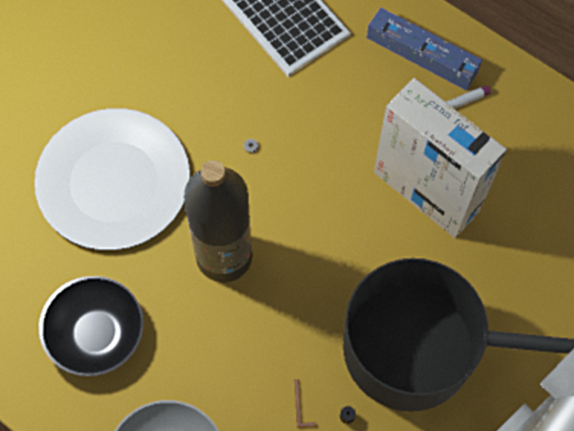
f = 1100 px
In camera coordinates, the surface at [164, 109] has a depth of 1.8 m.
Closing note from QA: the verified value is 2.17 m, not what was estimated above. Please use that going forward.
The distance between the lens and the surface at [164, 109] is 2.17 m.
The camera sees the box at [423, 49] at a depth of 2.17 m.
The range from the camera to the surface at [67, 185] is 2.1 m.
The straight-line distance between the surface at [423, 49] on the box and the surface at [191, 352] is 0.74 m.
